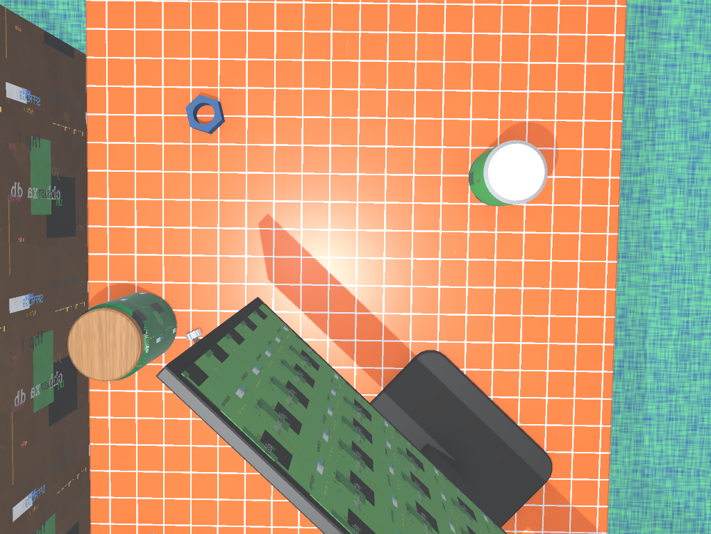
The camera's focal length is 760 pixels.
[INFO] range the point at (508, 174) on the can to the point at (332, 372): 27 centimeters
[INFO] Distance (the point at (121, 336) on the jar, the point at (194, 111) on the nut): 28 centimeters
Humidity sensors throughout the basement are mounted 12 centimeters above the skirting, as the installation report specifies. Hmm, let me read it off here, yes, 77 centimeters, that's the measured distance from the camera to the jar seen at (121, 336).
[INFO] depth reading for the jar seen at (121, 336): 77 centimeters
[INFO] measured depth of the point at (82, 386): 169 centimeters
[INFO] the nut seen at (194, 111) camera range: 88 centimeters
